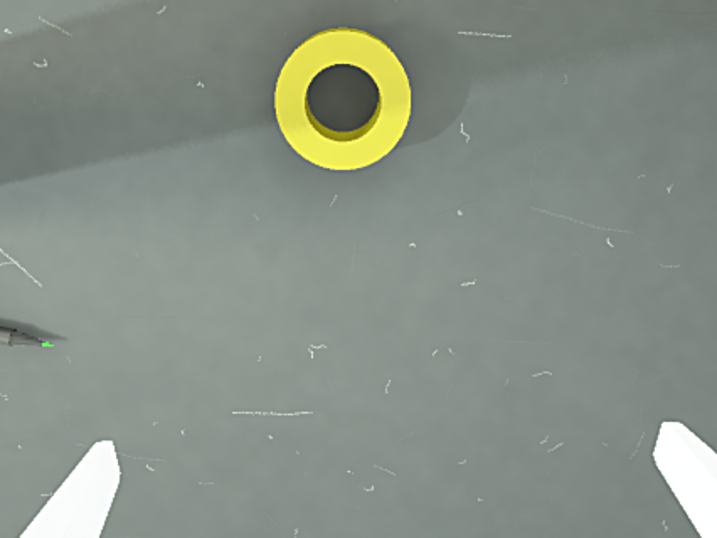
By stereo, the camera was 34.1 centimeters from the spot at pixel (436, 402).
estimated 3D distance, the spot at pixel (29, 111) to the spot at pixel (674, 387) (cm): 35.9
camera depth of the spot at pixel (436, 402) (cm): 34.1
